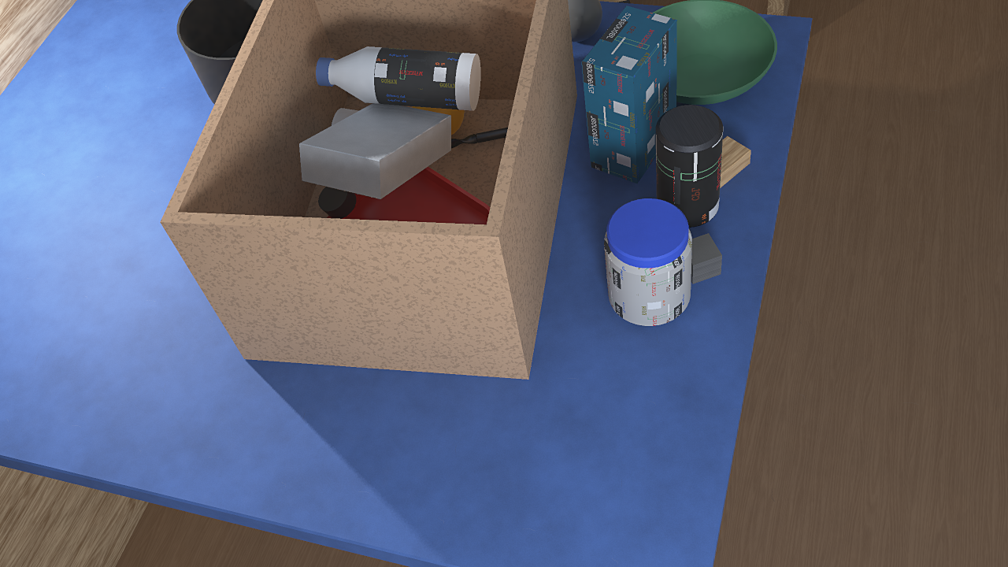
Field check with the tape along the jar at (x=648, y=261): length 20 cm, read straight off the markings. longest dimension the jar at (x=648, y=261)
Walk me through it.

Actual span = 20.0 cm, as given
So the length is 20.0 cm.
